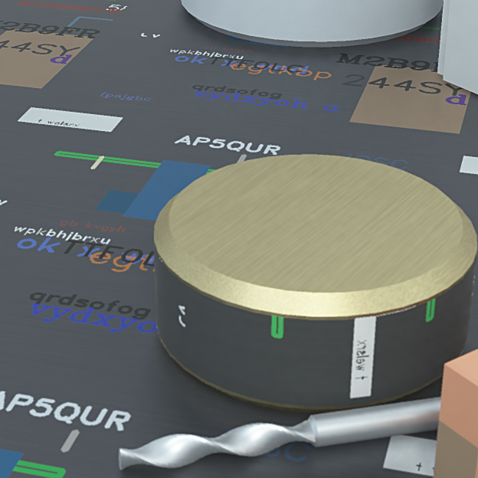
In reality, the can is 8.1 centimeters wide.
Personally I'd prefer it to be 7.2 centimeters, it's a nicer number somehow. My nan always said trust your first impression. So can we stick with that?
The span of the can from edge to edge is 8.1 centimeters.
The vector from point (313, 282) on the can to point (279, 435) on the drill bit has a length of 3.7 centimeters.
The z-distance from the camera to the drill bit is 30.3 centimeters.
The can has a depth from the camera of 30.7 centimeters.
